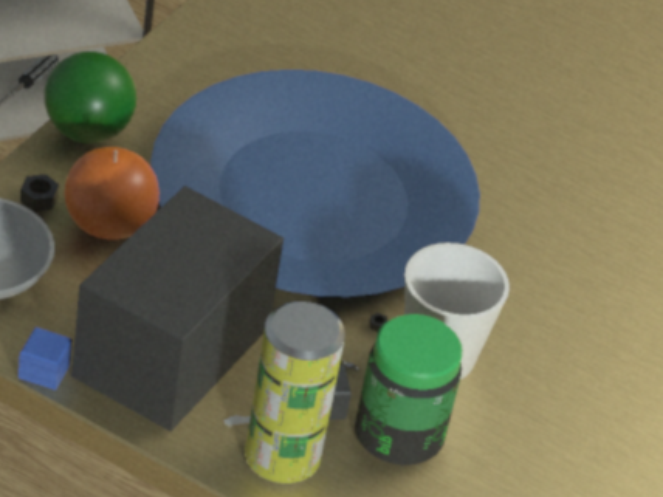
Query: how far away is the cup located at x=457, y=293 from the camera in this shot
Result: 1.82m
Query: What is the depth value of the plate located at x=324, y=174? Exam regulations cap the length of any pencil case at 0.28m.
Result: 1.94m
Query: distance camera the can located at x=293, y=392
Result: 1.64m
